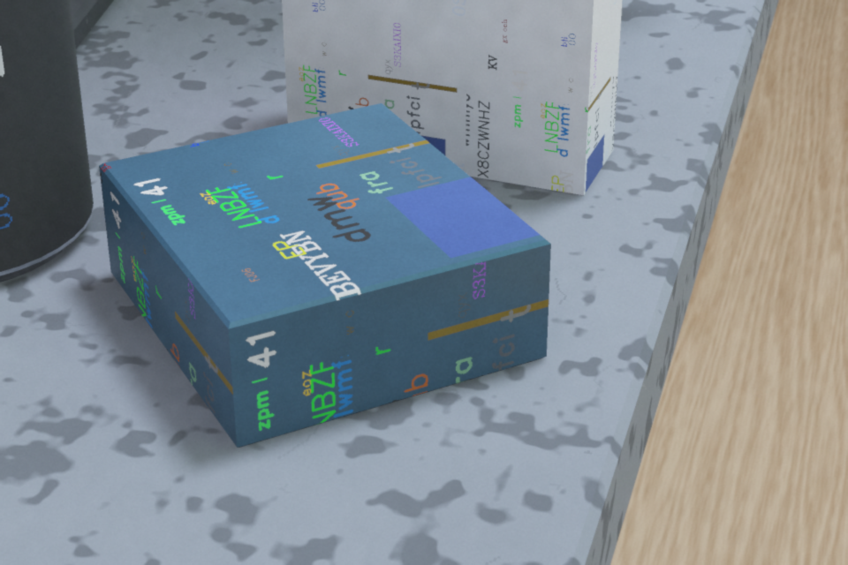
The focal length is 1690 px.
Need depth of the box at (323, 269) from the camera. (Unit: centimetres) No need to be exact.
33 cm.
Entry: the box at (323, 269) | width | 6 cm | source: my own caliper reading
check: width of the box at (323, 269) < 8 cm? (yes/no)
Yes.
